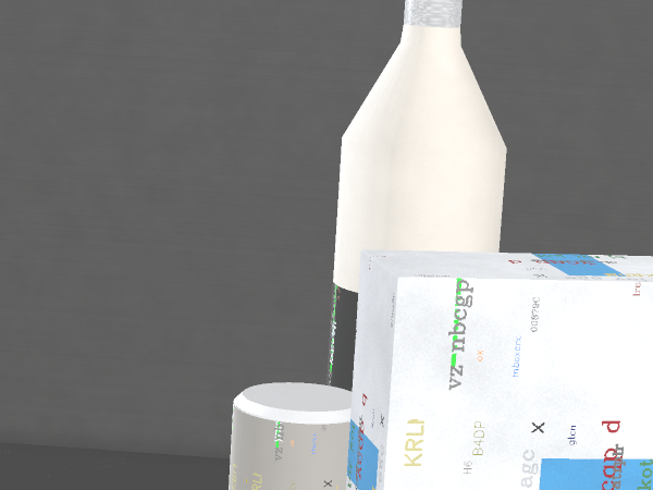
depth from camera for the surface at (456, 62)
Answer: Looks like 1109mm.
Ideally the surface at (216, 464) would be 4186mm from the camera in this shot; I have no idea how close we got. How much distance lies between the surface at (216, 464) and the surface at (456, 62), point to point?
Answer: approx 2988mm
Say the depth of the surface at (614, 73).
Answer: Close to 3938mm.
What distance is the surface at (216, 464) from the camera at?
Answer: It's roughly 4039mm from the lens.
